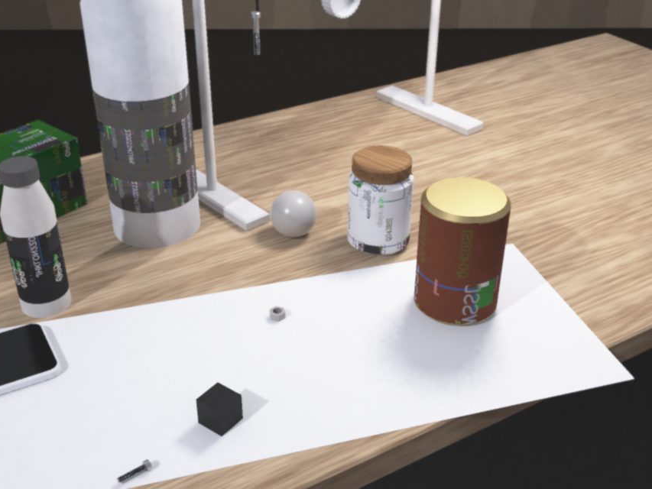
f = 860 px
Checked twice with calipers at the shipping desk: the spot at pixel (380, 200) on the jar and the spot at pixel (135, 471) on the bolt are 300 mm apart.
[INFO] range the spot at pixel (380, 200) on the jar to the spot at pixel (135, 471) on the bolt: 300 mm.
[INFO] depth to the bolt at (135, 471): 531 mm.
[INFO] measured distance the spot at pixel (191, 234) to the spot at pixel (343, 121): 286 mm.
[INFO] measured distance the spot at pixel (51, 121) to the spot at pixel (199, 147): 1620 mm.
